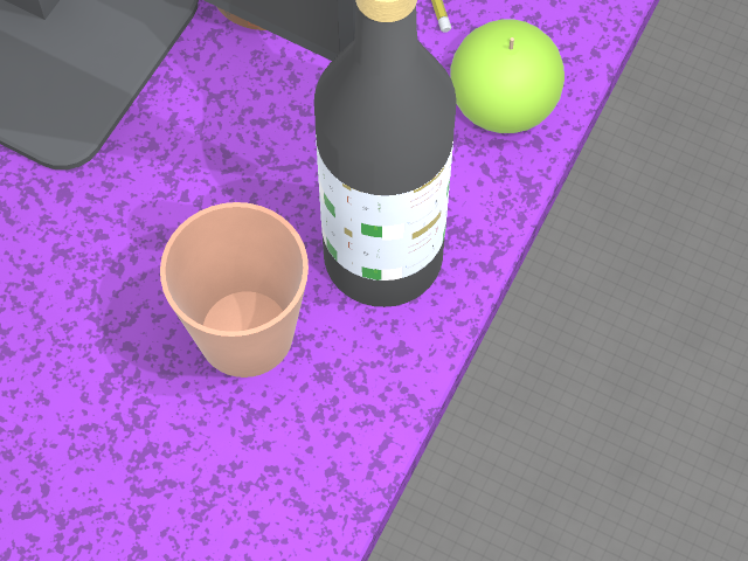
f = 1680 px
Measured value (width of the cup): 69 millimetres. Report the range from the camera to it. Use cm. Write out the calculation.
True size ≈ 6.9 cm (as stated)
Edge pixels: (183, 324), (303, 244)
Size in pixels = √((303 - 183)² + (324 - 244)²) = 144 px
Depth = focal length × true size / size in pixels = 1680 × 6.9 / 144 = 80.5 cm
